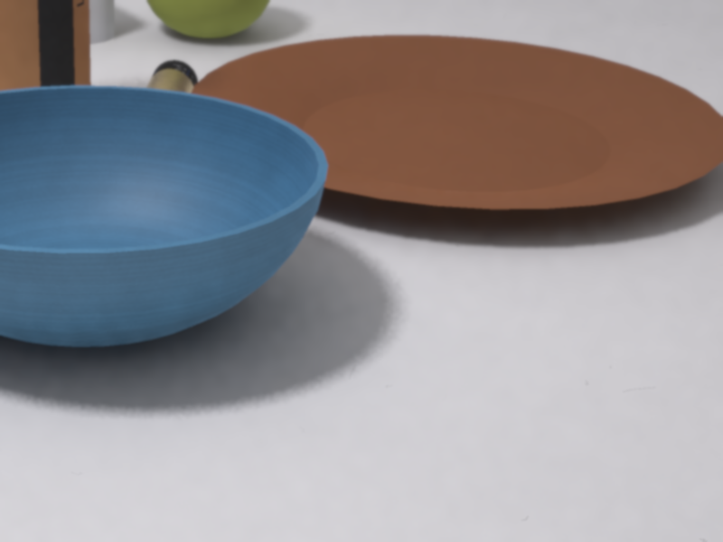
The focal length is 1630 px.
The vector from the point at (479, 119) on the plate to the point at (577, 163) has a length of 0.06 metres.
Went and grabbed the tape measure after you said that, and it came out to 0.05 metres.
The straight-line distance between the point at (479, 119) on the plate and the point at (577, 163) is 0.05 metres.
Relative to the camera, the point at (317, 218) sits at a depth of 0.49 metres.
